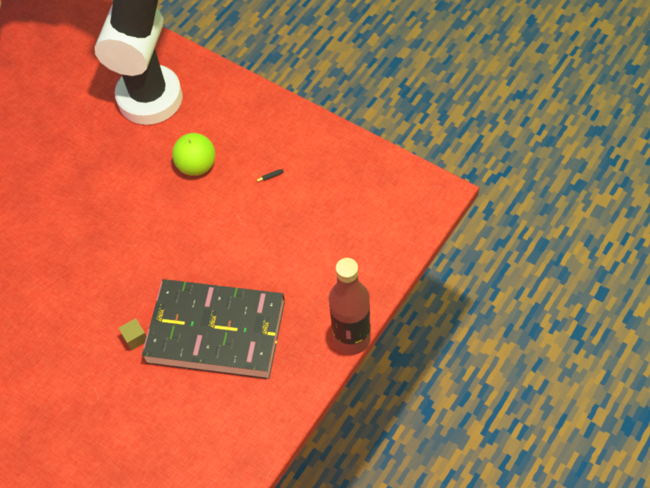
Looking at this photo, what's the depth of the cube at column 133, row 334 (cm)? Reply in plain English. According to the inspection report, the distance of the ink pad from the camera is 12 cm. The camera is separated from the cube at column 133, row 334 by 154 cm.
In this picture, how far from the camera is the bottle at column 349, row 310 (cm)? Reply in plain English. The bottle at column 349, row 310 sits 140 cm from the camera.
